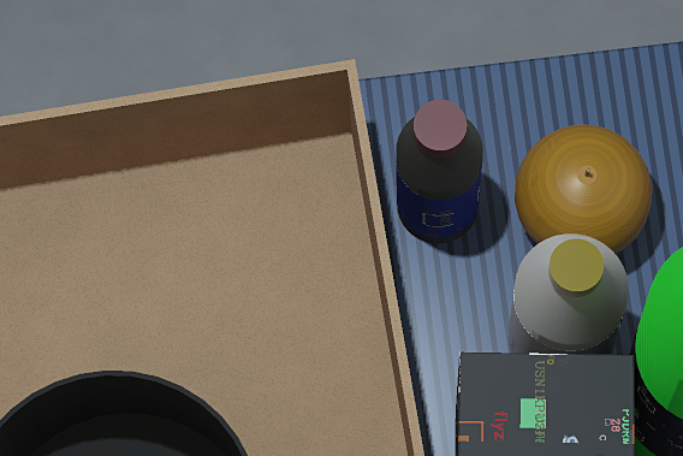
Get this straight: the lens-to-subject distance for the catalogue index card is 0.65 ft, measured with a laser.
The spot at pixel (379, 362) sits 5.6 ft from the camera.
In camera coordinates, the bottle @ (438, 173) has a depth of 5.3 ft.
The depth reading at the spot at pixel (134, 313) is 5.6 ft.
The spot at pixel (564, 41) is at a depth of 8.2 ft.
